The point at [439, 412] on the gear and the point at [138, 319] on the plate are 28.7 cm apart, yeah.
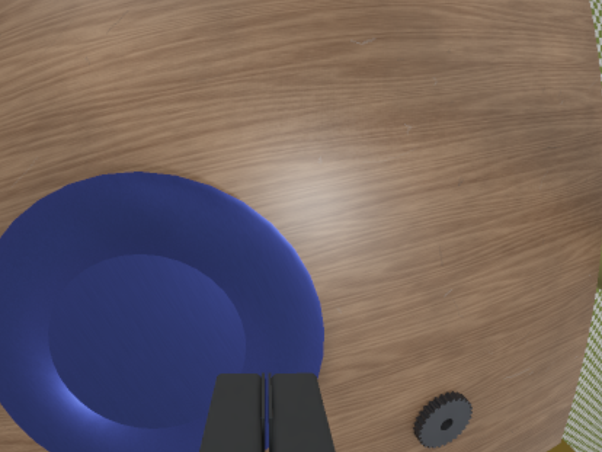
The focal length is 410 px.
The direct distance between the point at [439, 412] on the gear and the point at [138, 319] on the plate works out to 28.7 cm.
